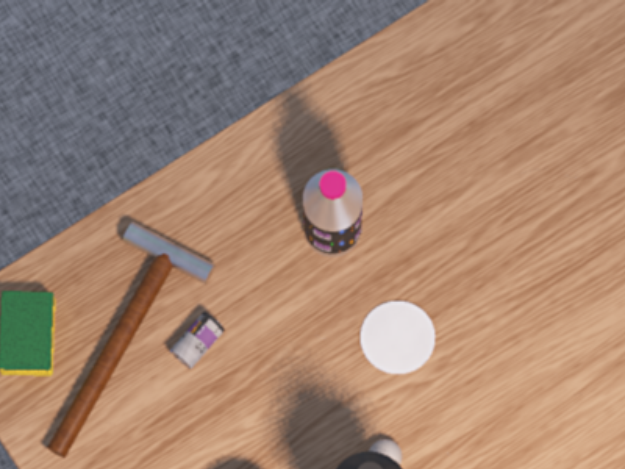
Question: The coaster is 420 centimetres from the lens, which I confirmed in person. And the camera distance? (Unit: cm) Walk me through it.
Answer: Depth = 420.0 cm (given)
There's nothing to calculate: the depth is 420.0 cm.
